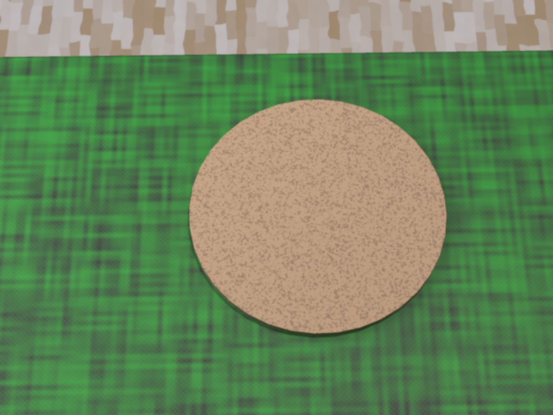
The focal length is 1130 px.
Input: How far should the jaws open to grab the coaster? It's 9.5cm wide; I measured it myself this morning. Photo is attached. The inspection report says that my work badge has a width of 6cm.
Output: 9.5cm
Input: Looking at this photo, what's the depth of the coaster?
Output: 42.1cm
